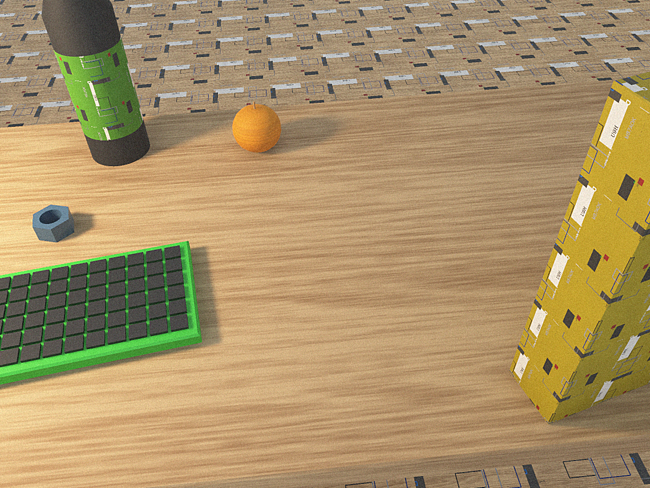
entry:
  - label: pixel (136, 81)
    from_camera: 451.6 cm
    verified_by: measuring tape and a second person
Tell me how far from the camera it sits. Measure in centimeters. 451.6 centimetres
